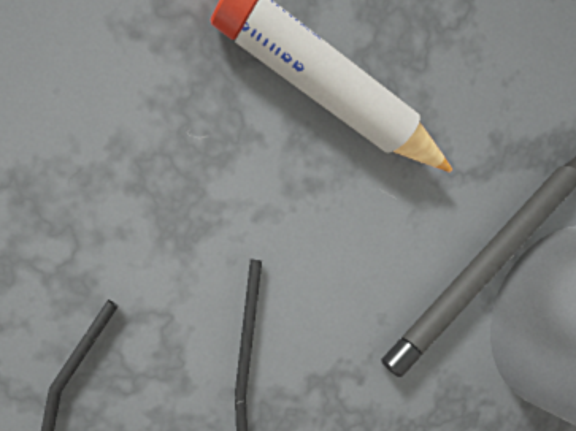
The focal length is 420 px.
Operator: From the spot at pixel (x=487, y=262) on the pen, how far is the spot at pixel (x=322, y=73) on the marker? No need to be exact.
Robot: 10 cm
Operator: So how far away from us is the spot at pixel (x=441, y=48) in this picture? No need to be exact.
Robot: 18 cm
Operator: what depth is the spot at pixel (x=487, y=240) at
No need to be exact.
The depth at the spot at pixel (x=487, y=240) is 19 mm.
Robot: 19 mm can't be right. It looks like about 19 cm.
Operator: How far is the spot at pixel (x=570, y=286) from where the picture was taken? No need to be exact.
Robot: 17 cm
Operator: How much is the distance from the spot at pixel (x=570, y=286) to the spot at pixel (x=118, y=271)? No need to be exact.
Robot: 16 cm
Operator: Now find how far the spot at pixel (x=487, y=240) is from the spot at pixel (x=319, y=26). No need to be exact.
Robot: 11 cm
